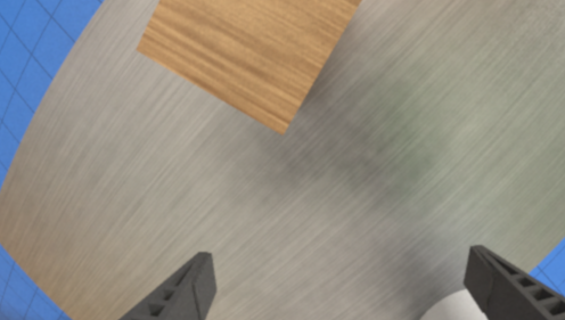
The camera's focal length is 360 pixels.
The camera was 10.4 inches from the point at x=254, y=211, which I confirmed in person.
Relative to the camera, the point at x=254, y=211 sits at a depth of 10.4 inches.
